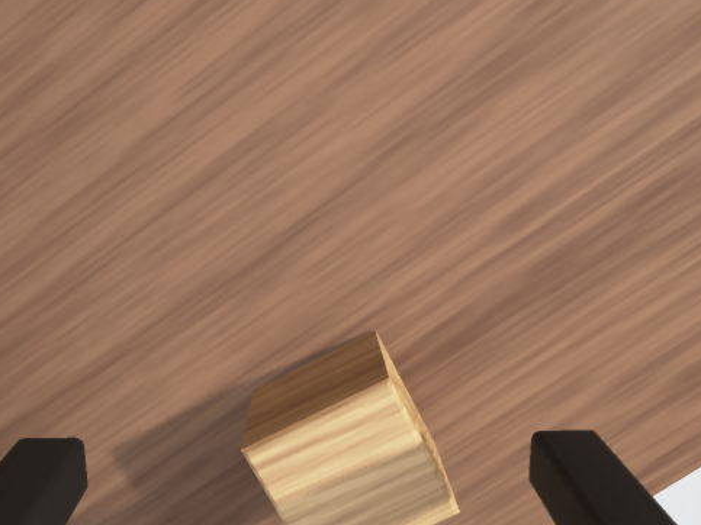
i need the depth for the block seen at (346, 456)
14.7 centimetres or so.
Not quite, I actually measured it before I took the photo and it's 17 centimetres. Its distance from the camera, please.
17 centimetres.
